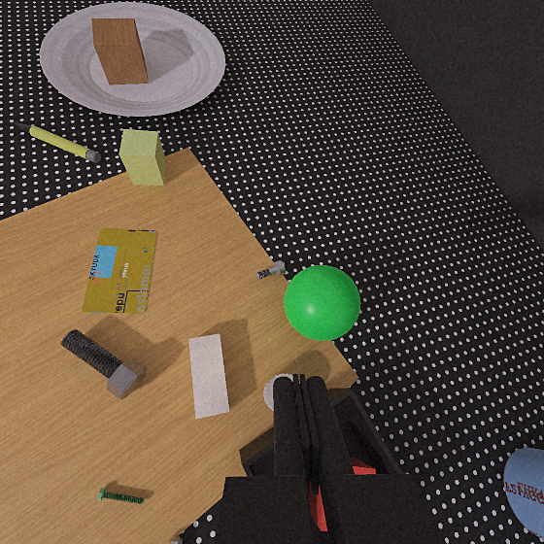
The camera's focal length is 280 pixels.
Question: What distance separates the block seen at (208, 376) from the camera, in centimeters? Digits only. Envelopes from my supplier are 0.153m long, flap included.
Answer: 23.2

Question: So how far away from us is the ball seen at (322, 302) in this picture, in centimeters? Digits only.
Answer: 22.1

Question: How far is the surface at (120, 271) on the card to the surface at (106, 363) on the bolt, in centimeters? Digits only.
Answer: 8.8

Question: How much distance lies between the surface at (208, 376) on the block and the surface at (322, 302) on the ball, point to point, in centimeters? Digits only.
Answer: 11

